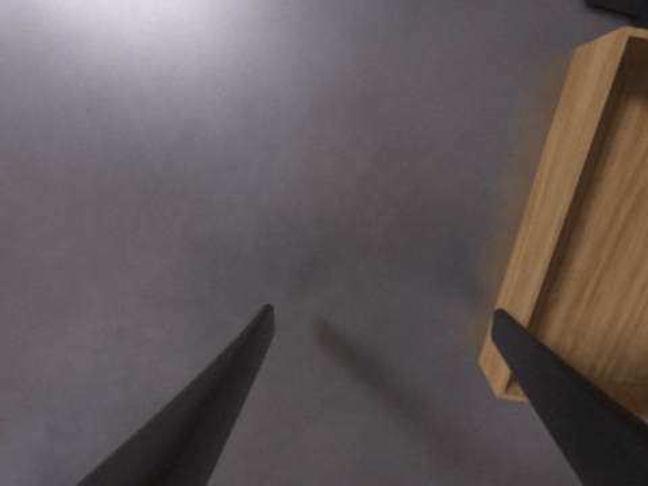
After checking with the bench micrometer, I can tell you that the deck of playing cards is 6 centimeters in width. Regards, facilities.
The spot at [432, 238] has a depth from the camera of 16 centimeters.
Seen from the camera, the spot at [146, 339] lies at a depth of 19 centimeters.
